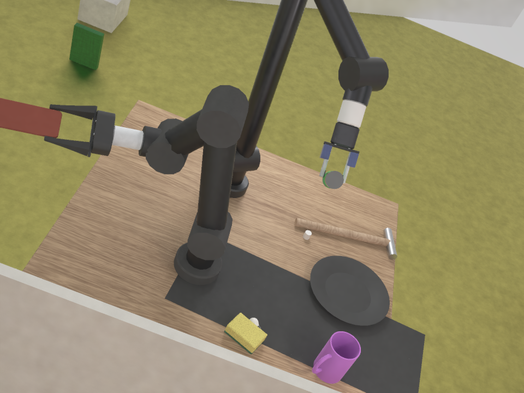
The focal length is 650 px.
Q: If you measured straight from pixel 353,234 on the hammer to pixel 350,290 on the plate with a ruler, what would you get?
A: 0.21 metres
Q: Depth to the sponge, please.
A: 1.58 metres
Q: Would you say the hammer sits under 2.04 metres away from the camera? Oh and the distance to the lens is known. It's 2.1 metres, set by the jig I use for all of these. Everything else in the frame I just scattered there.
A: no
